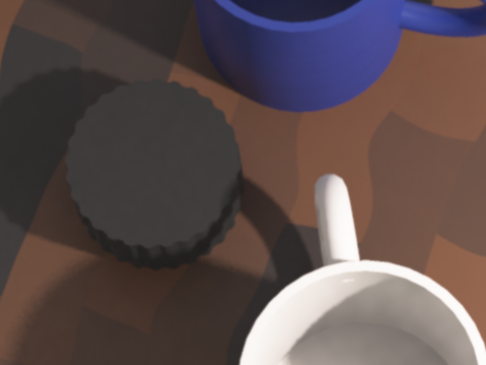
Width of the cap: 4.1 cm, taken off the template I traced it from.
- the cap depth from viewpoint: 61.8 cm
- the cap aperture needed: 4.1 cm
